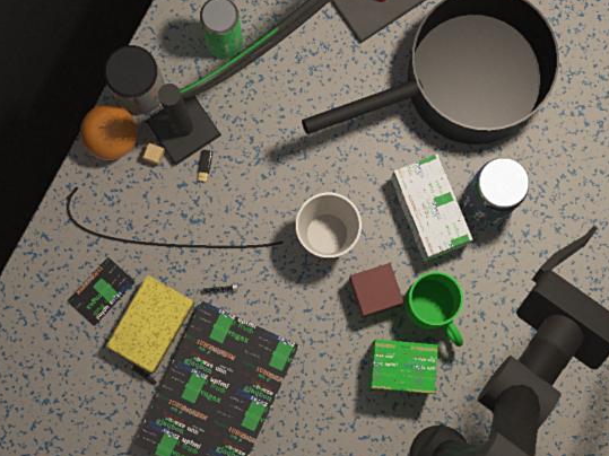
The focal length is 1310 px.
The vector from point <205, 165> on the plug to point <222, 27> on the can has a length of 0.7ft.
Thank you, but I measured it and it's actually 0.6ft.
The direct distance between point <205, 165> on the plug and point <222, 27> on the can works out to 0.6ft.
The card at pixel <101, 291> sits 5.3ft from the camera.
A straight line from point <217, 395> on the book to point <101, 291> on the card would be 0.6ft long.
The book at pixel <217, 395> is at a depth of 5.2ft.
